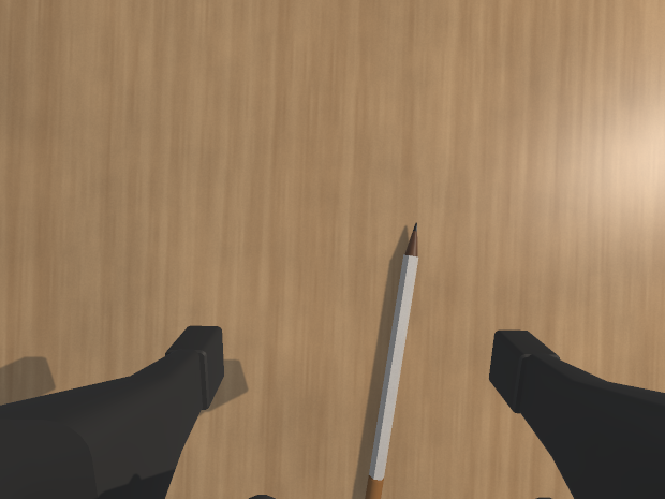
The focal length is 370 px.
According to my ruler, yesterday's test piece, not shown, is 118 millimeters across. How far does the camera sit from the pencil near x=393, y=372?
~179 millimeters.
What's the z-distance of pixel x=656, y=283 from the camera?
~192 millimeters.
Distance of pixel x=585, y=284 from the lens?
~191 millimeters.
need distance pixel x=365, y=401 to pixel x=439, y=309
~59 millimeters.
